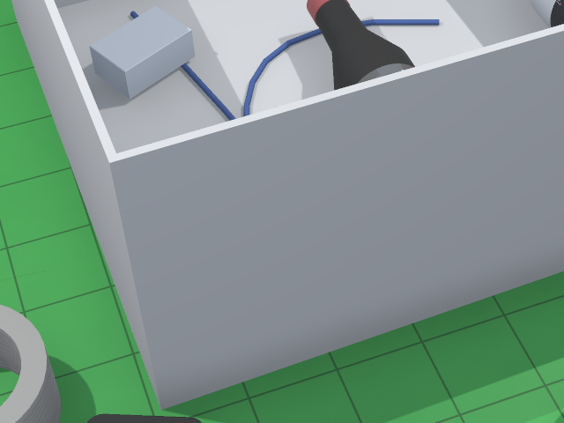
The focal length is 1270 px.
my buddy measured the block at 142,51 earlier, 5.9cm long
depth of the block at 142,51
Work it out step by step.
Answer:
Real size: about 5.9 cm (given)
Opposite edges: (101, 77), (184, 24)
Size in the image = sqrt((184 - 101)^2 + (77 - 24)^2) = 98 px
Depth = focal length * real size / size in the image = 1270 * 5.9 / 98 = 76.5 cm
